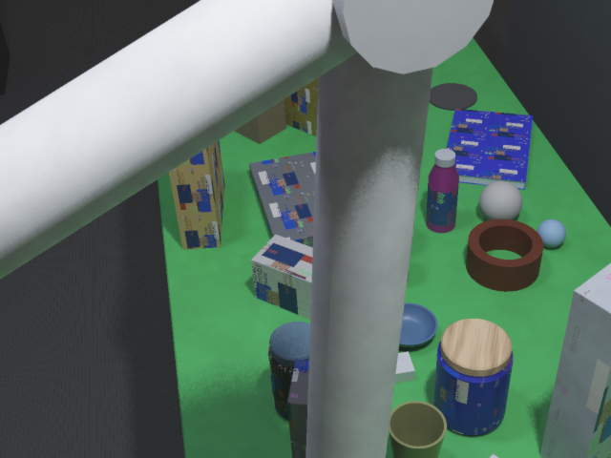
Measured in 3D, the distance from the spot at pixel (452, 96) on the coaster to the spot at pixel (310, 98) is 11.7 inches.
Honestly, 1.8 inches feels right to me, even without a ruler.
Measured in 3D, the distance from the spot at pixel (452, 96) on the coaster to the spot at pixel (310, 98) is 11.7 inches.
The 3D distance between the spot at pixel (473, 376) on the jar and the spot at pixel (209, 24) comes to 25.4 inches.
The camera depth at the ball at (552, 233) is 51.1 inches.
